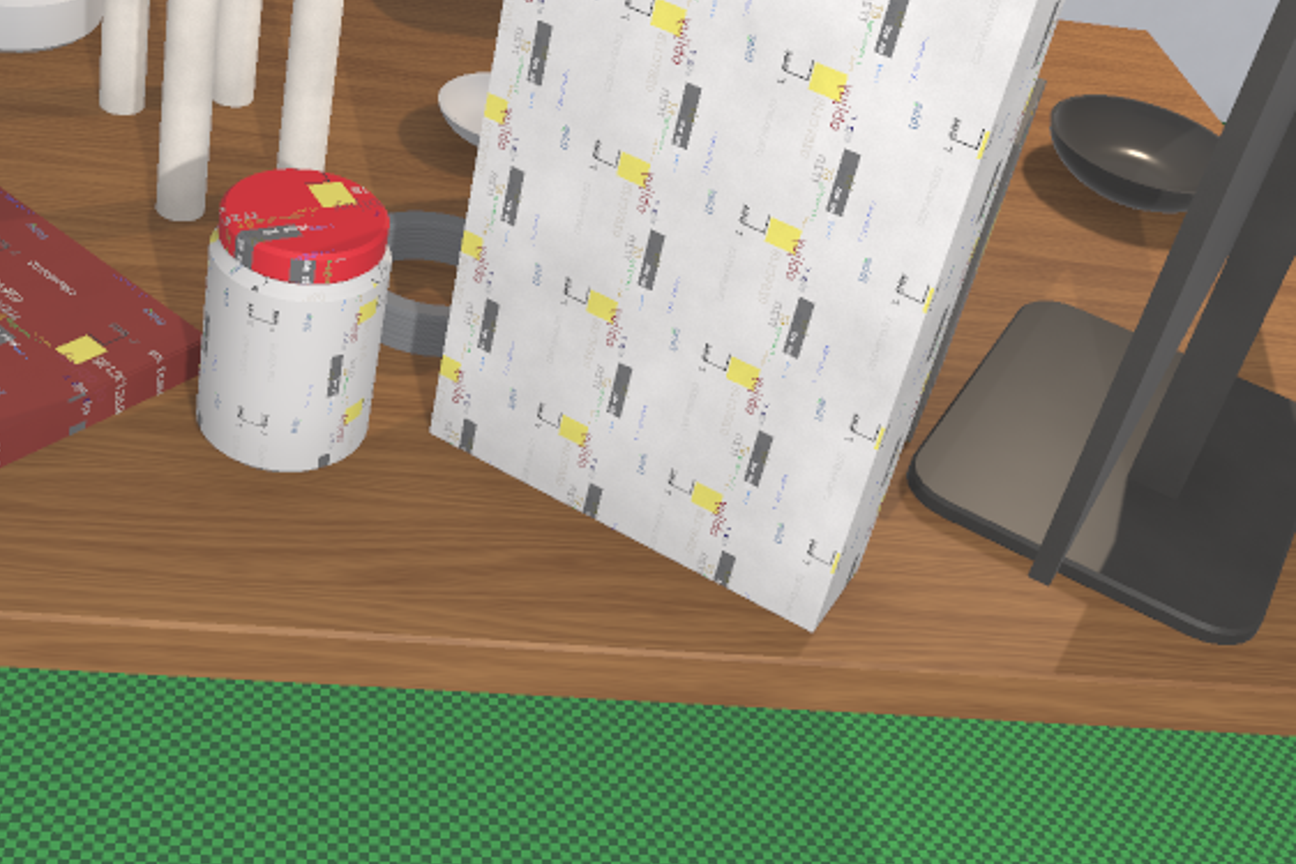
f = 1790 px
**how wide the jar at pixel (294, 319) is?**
roughly 0.072 m

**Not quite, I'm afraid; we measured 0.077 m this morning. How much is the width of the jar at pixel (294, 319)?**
0.077 m

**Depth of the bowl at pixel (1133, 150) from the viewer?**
roughly 1.255 m

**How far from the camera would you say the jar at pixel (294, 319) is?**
roughly 0.771 m

